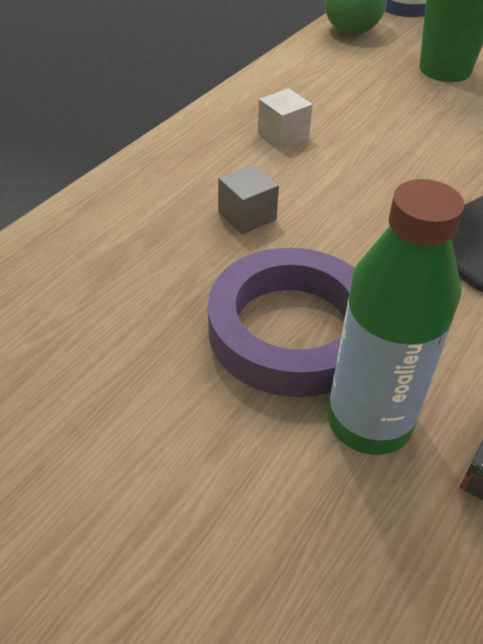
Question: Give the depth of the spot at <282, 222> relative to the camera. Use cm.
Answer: 53.9 centimetres

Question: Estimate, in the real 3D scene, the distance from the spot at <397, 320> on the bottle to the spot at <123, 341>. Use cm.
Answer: 20.1 centimetres

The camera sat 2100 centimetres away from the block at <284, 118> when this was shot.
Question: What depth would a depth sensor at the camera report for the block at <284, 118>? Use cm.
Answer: It looks closer to 58.9 centimetres, so I'd double-check that 2100 centimetres.

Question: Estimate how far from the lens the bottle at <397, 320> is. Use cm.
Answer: 31.7 centimetres

